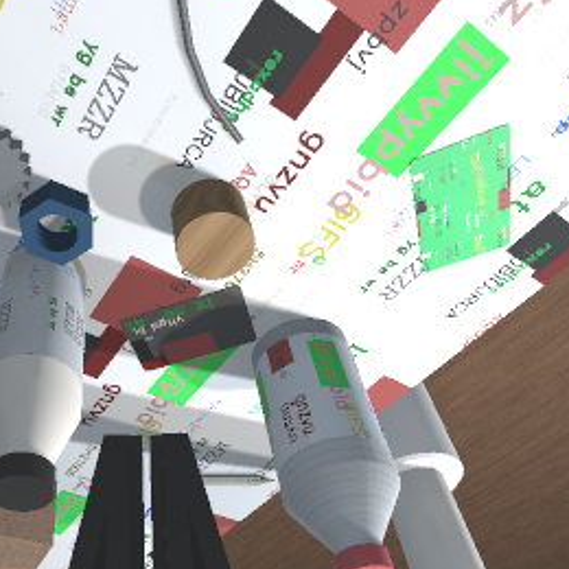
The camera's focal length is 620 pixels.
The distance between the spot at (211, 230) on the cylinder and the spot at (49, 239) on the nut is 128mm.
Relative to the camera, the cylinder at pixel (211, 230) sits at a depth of 453mm.
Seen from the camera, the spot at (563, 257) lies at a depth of 608mm.
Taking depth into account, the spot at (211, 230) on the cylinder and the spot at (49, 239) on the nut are 128mm apart.
